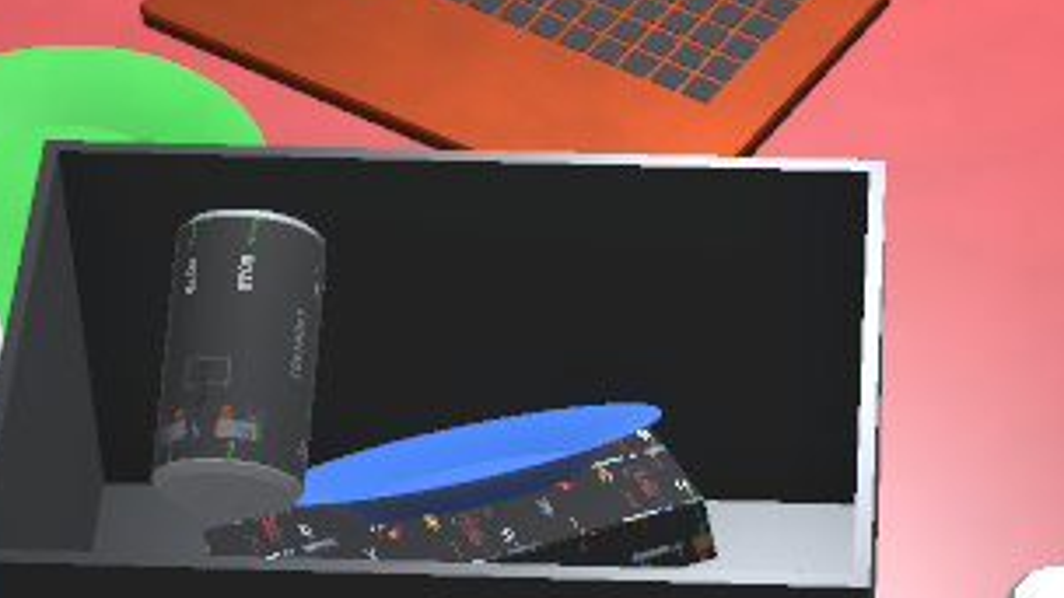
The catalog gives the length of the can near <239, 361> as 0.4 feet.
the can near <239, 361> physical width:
0.2 feet.
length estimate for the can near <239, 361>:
0.4 feet.
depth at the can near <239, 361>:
6.7 feet.
